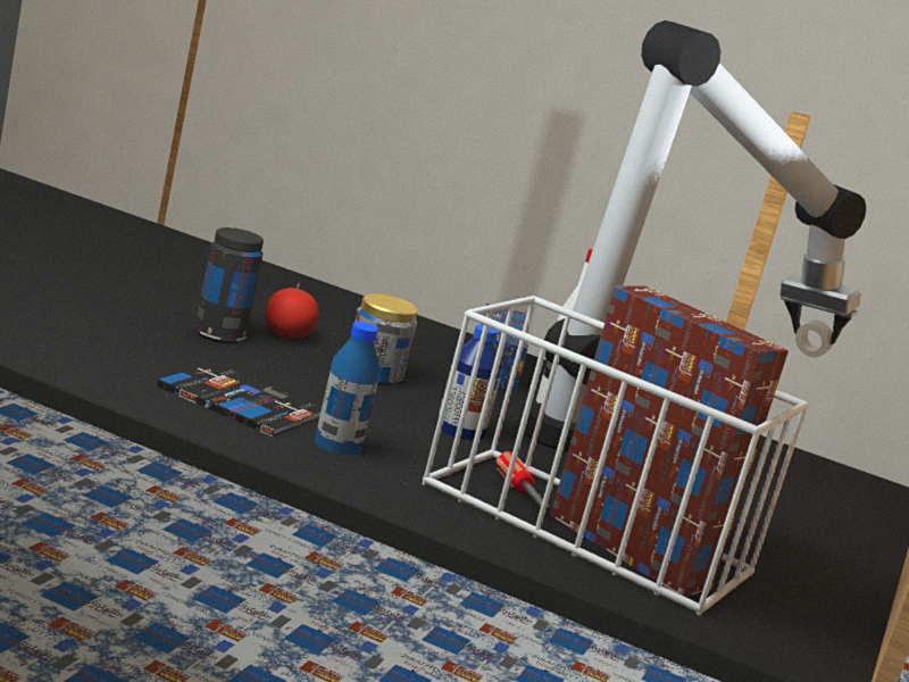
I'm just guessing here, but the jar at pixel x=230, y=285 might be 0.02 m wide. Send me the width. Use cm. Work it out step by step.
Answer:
Depth ≈ 197.9 cm
Edge pixels: (204, 280), (254, 291)
Apparent size = √((254 − 204)² + (291 − 280)²) = 51 px
Focal length ≈ 1460 px
Real size = depth × apparent size / focal length = 197.9 × 51 / 1460 = 6.9 cm
